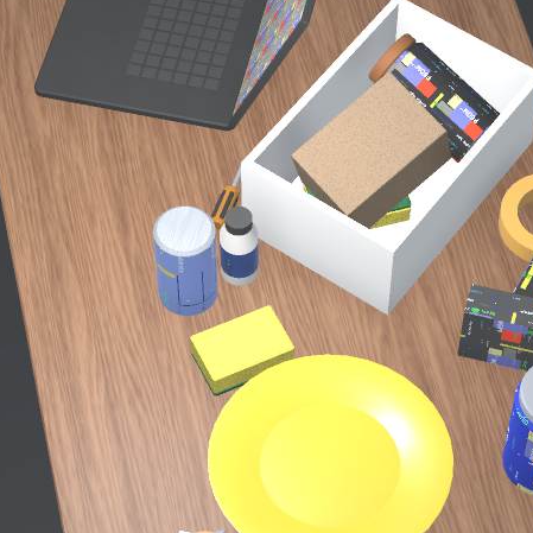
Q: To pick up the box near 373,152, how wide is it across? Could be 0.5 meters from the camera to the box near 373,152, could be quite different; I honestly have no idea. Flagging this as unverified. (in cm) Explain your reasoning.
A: Depth ~ 215.1 cm
Endpoints: (320, 200), (425, 109)
Apparent size = sqrt((425 - 320)**2 + (200 - 109)**2) = 139 px
Focal length ~ 1980 px
True size = depth * apparent size / focal length = 215.1 * 139 / 1980 = 15.1 cm
